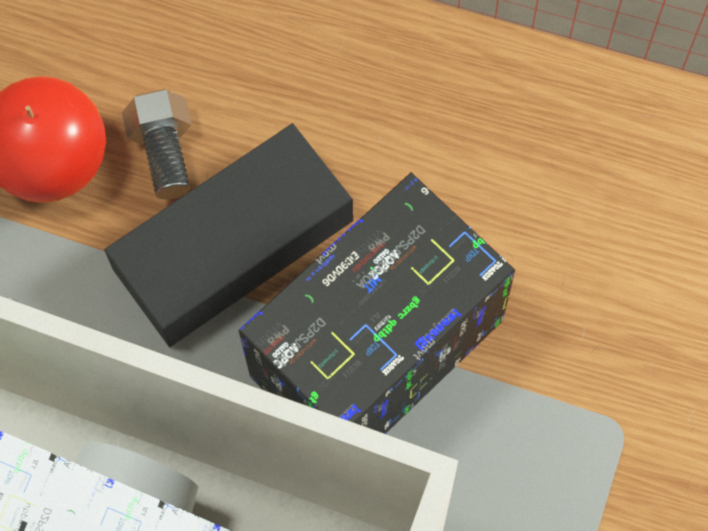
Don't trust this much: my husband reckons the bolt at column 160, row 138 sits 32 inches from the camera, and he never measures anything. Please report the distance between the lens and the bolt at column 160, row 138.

37 inches

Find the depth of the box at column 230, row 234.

35.8 inches

